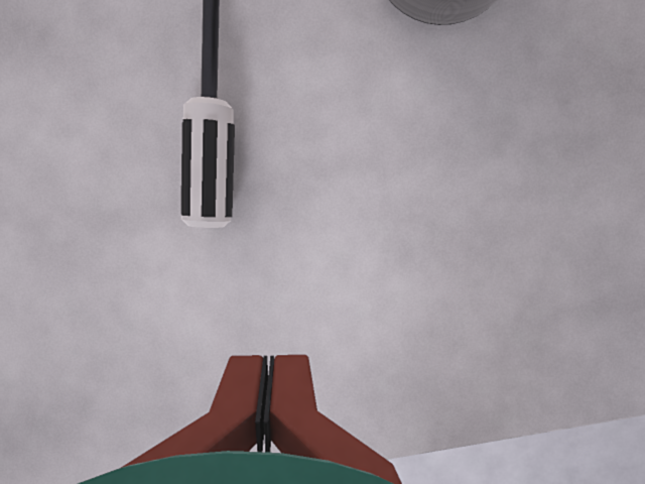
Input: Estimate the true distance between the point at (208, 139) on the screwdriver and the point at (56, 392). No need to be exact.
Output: 16 centimetres
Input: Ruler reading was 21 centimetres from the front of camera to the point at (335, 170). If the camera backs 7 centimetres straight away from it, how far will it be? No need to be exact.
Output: 28 centimetres
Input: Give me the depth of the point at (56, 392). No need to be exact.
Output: 23 centimetres
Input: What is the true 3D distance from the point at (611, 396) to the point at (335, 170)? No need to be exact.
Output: 18 centimetres
